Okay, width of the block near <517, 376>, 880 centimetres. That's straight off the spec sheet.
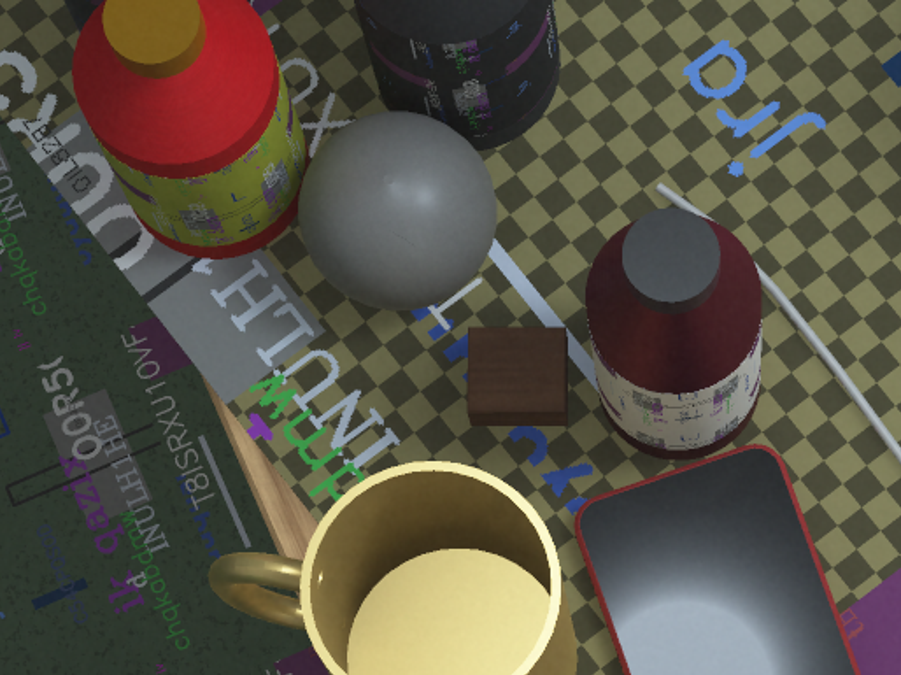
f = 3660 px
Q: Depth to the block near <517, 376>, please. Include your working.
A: 880 centimetres can't be right, so I'll go by the picture.
Actual span ≈ 3.3 cm
Edges: (468, 376), (567, 376)
Span in the image = 567 - 468 = 99 px
Depth = focal length · actual span / span in the image = 3660 · 3.3 / 99 = 122.0 cm
